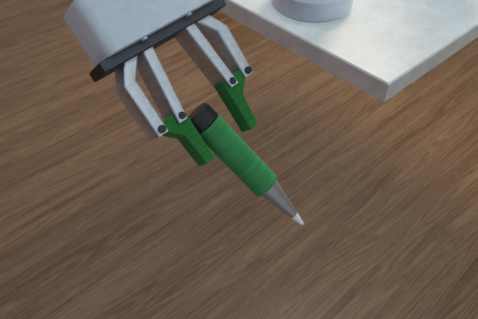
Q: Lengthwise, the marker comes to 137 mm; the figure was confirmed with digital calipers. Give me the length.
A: Along its longest axis, the marker measures 137 mm.
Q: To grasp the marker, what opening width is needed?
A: The physical width of the marker comes out to 23 mm.
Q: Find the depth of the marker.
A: The camera sees the marker at a depth of 384 mm.
